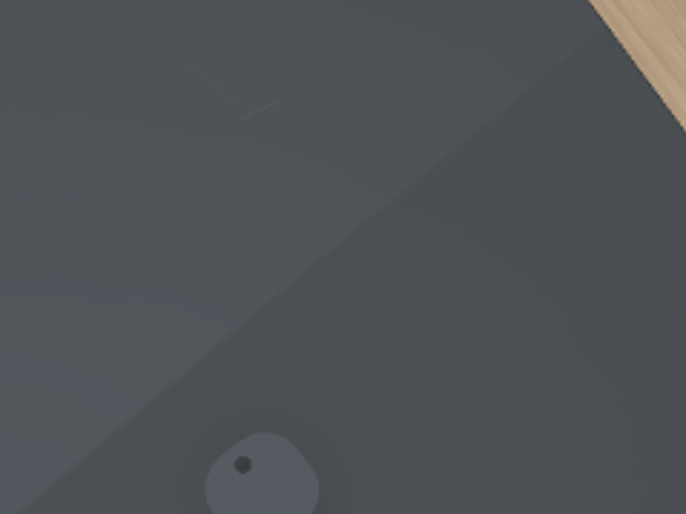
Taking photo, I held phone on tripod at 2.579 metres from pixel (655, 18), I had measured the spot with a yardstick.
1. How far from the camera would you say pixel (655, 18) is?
2.579 metres
